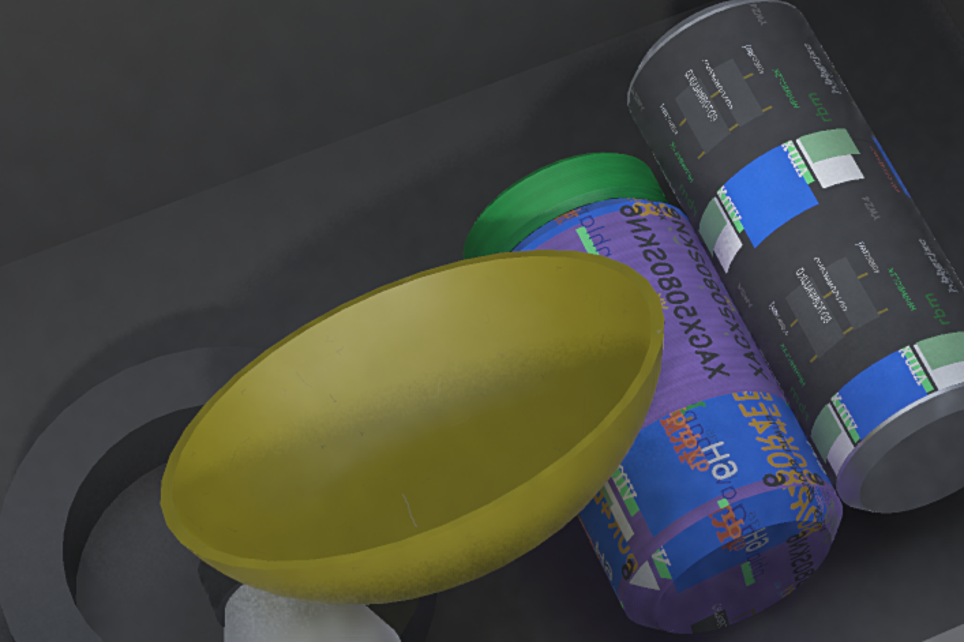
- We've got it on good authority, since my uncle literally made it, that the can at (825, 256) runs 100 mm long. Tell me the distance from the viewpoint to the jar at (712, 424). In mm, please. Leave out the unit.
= 601
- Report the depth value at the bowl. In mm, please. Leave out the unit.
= 607
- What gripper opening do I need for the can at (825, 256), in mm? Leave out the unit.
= 37
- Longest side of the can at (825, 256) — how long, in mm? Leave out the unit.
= 100
